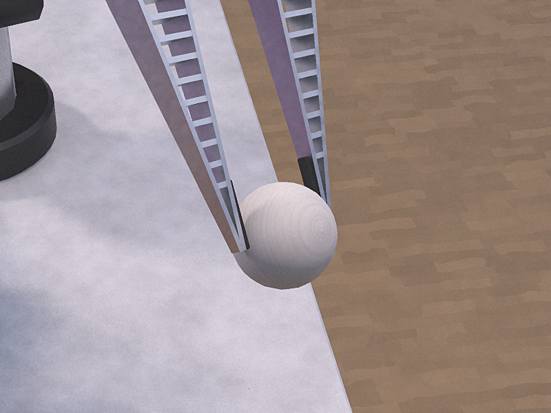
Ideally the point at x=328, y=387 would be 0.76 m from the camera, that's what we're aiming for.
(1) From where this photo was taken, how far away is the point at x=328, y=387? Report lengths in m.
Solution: Approximately 0.898 metres.
